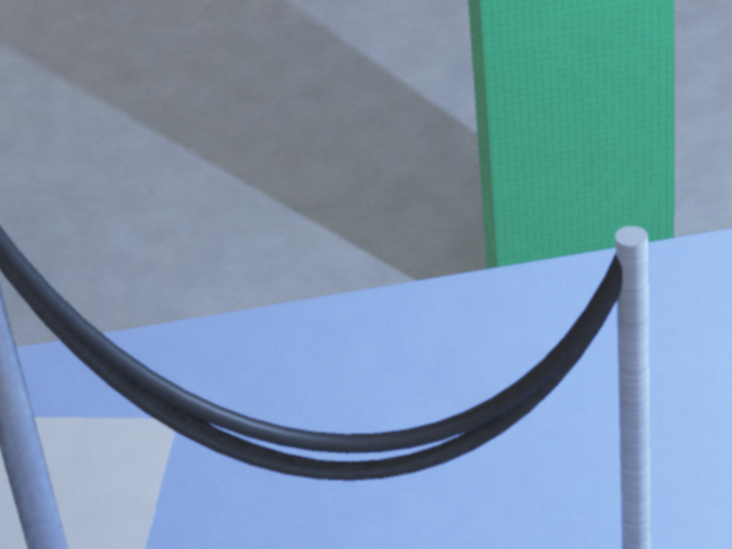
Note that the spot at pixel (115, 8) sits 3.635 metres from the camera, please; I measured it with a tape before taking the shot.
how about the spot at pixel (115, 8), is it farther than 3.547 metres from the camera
Yep

